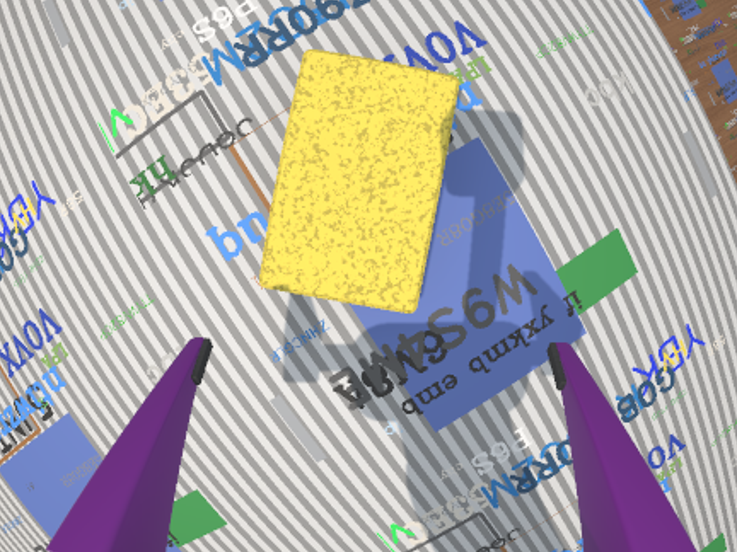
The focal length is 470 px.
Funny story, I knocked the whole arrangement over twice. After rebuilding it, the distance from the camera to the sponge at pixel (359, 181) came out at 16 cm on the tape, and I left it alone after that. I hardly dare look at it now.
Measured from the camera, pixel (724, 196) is 18.5 cm away.
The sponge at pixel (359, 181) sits 16 cm from the camera.
